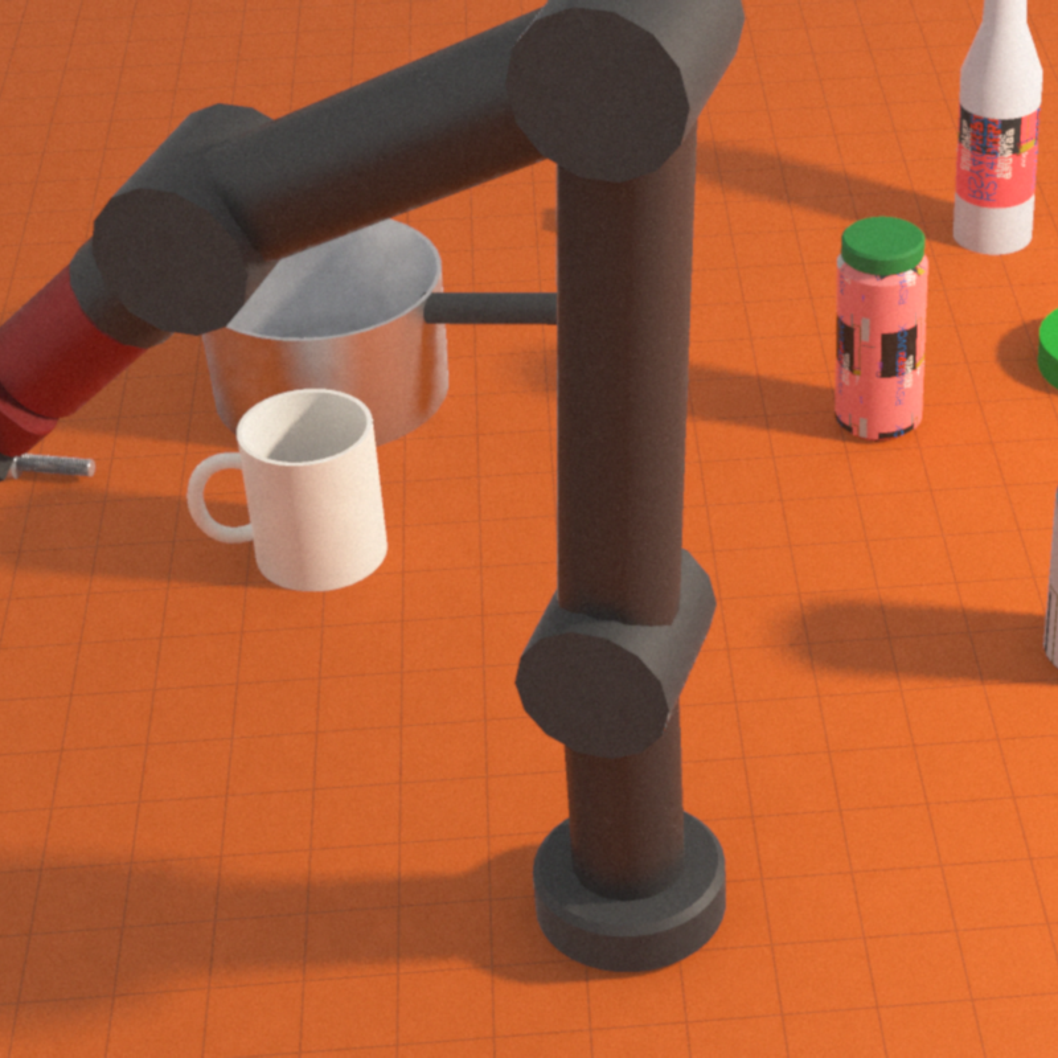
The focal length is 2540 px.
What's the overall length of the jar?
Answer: Somewhere around 15 cm.
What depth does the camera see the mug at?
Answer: 157 cm, roughly.
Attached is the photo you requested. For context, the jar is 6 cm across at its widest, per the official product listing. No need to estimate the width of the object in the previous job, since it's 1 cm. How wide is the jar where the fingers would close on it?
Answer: 6 cm
